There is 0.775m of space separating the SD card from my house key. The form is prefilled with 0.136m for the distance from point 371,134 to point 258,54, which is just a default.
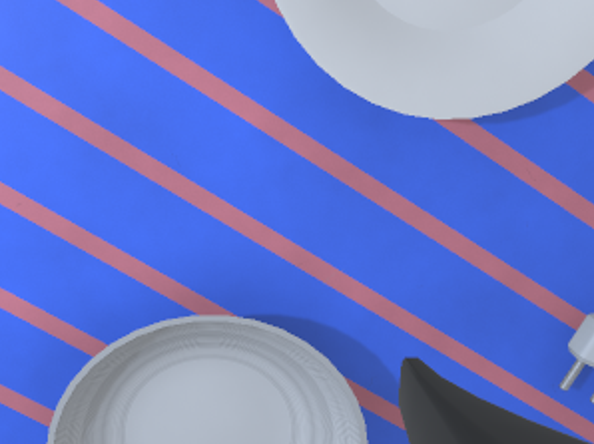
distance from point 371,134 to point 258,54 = 0.062m
